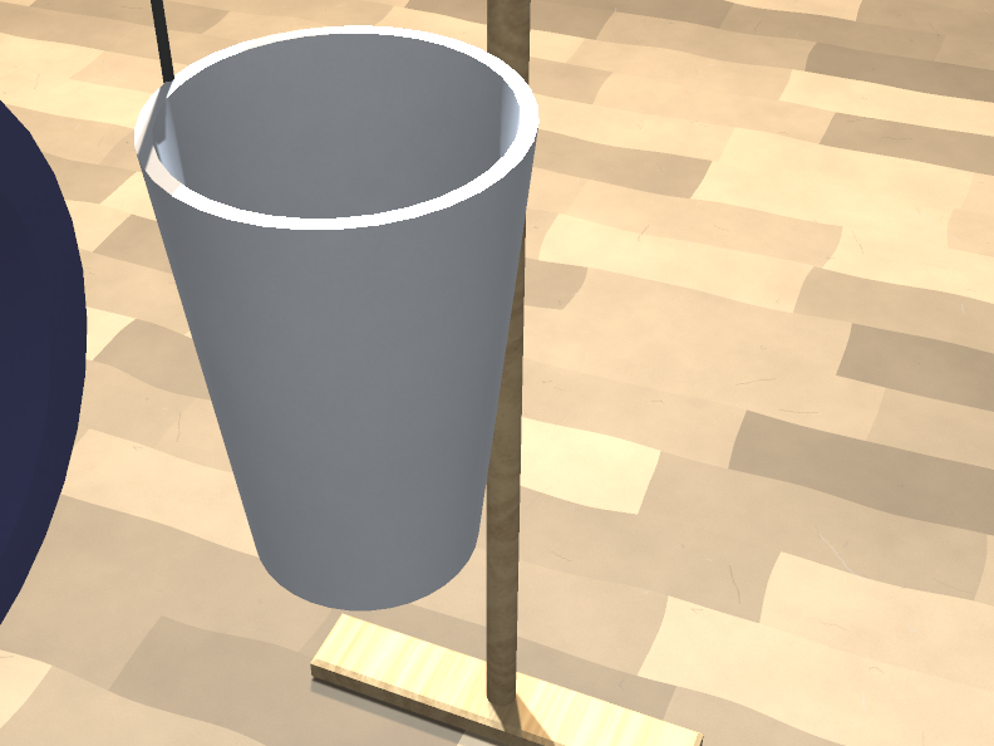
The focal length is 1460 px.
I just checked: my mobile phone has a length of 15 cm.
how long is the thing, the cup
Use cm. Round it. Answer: 11
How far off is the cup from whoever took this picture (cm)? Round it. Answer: 23
